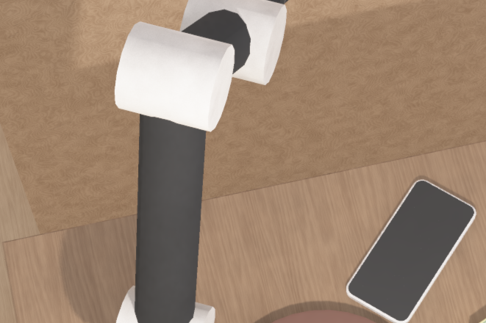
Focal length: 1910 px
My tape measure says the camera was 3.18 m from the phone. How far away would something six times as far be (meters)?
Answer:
19.08 m.
